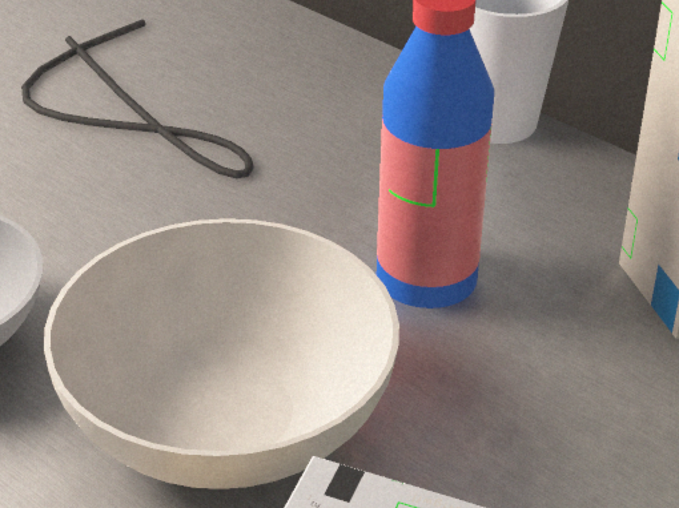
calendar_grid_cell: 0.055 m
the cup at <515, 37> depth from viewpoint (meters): 0.886
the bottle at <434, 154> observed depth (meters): 0.758
